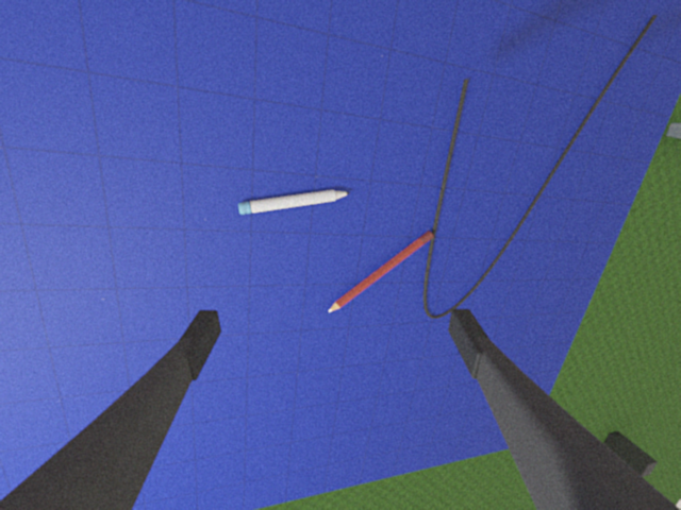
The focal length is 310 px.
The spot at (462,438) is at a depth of 53cm.
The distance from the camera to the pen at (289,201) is 29cm.
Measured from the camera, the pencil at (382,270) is 35cm away.
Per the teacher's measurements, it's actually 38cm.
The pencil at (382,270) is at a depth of 38cm.
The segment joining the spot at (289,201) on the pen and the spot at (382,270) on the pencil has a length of 14cm.
